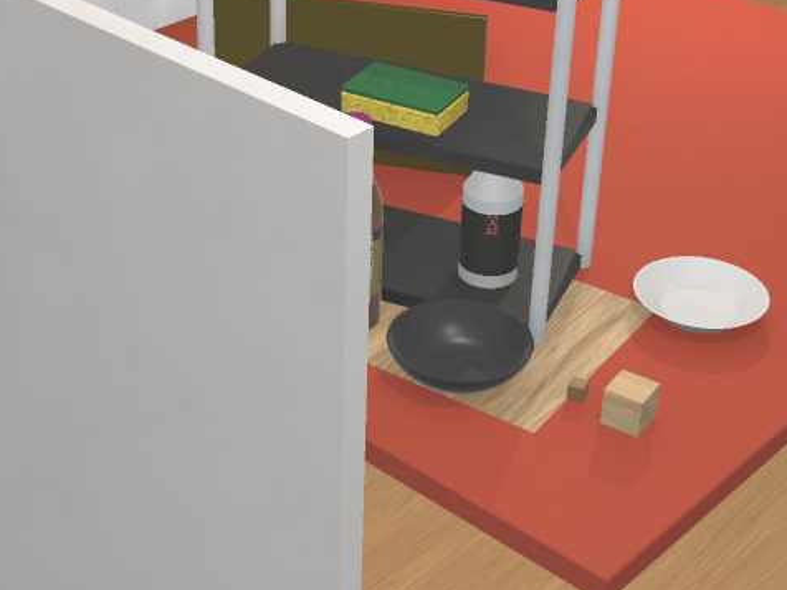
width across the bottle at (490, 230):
0.06 meters.
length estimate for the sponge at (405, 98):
0.12 meters.
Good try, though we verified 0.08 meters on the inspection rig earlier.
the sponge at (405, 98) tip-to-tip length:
0.08 meters.
